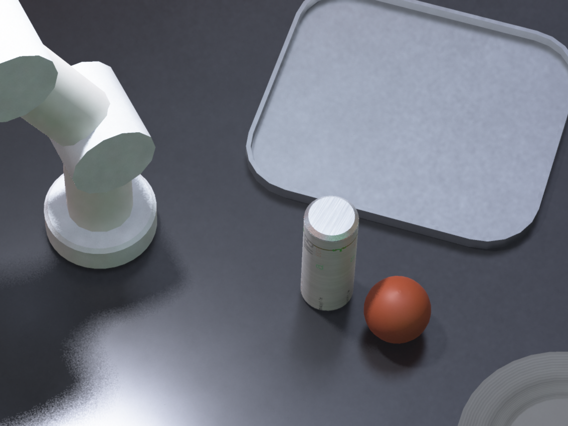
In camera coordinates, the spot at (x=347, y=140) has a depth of 2.5 m.
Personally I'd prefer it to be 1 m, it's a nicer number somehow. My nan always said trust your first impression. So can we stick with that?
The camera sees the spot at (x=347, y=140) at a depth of 2.5 m.
